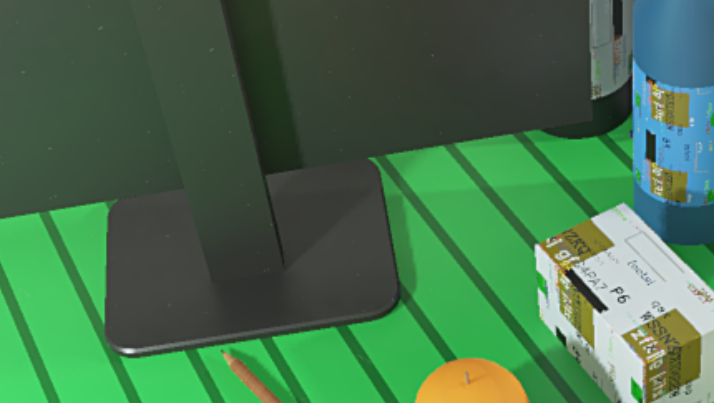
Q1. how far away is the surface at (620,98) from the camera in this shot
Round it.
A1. Around 116 cm.

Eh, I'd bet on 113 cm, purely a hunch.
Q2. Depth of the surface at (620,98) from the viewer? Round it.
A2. Around 116 cm.

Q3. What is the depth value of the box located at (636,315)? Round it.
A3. Around 94 cm.

